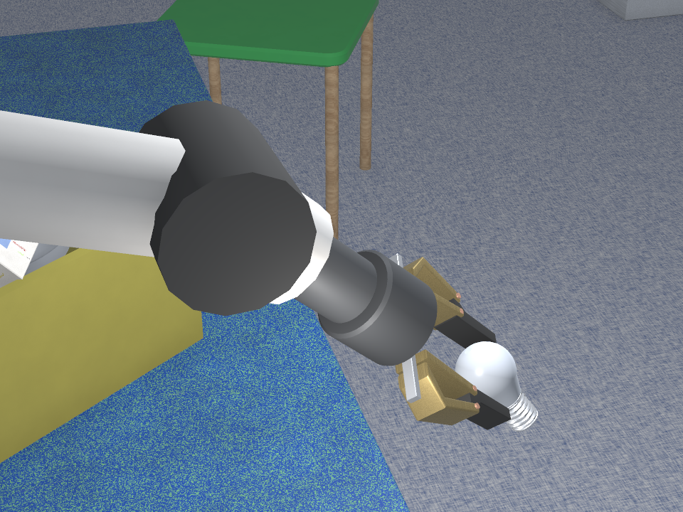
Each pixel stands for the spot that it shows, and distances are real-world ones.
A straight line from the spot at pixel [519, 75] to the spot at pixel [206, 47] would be 1.297 meters long.
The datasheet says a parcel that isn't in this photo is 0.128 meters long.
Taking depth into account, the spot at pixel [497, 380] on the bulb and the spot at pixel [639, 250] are 1.817 meters apart.
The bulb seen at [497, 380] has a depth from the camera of 0.925 meters.
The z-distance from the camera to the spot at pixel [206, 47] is 2.465 meters.
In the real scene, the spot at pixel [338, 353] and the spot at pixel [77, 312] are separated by 1.237 meters, point to point.
